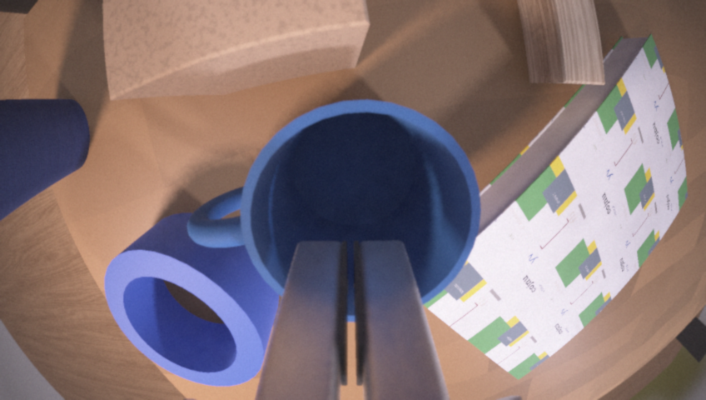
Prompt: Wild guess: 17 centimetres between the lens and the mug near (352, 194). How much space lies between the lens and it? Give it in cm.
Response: 15.1 centimetres.

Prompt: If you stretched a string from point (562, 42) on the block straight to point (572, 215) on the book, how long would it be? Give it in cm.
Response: 9.5 centimetres.

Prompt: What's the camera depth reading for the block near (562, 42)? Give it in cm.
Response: 9.7 centimetres.

